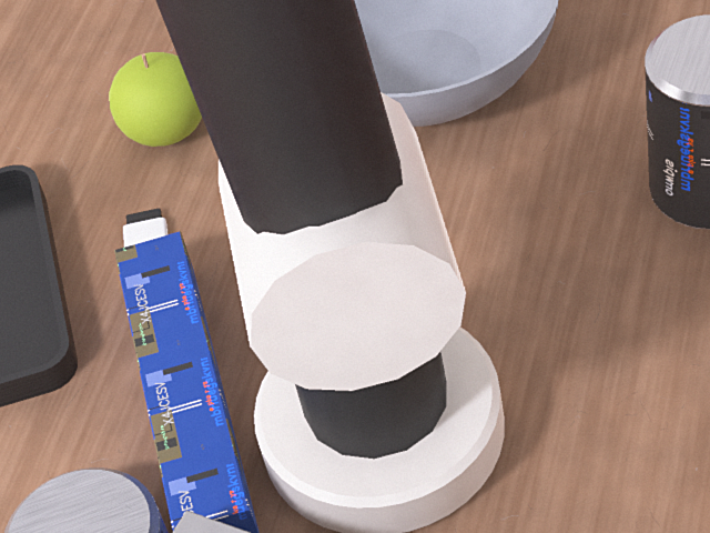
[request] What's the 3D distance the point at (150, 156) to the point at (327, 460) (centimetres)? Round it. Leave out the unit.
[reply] 31
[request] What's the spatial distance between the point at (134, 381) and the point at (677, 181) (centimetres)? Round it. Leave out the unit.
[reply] 34
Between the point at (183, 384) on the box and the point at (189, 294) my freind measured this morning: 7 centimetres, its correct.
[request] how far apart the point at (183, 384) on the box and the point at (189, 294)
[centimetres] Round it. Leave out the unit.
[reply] 7
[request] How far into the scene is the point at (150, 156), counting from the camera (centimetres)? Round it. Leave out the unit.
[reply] 124
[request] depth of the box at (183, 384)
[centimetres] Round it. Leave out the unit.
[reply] 105
